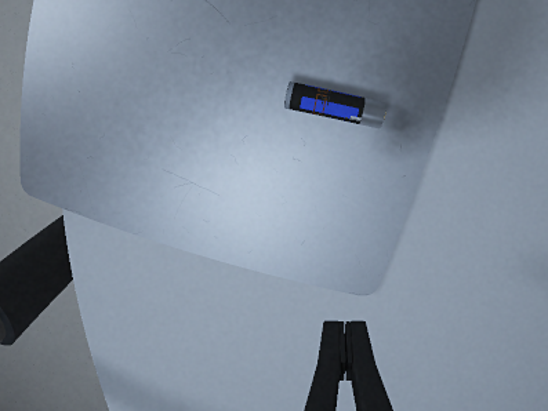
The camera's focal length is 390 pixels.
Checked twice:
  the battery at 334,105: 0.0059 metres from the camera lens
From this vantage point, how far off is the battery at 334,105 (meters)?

0.0059 metres can't be right. It looks like about 0.236 metres.

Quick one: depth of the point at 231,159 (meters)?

0.279 metres

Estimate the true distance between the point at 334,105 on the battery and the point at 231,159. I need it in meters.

0.087 metres

